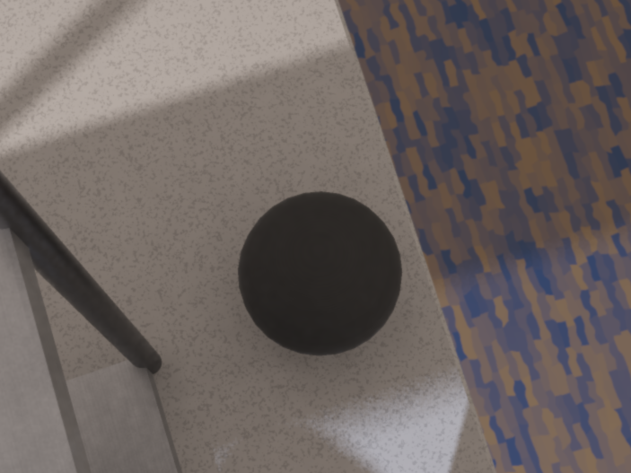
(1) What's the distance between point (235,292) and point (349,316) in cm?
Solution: 7.7
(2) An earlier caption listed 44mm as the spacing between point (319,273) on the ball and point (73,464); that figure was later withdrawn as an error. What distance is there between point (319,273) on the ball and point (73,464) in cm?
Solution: 17.7
